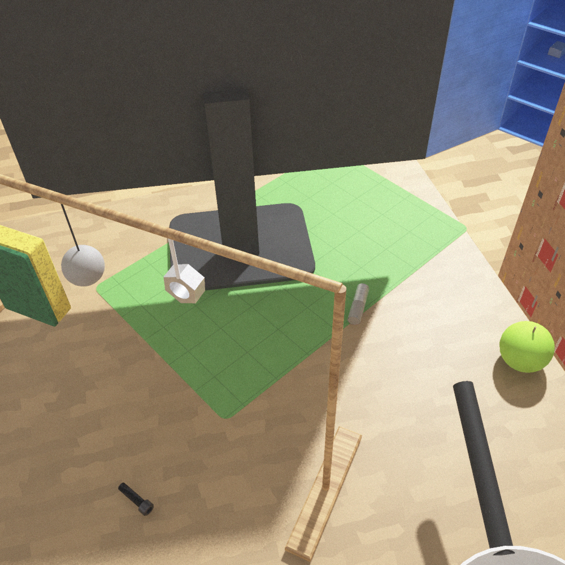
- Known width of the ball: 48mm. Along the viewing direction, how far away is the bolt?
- roughly 887mm
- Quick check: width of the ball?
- 48mm
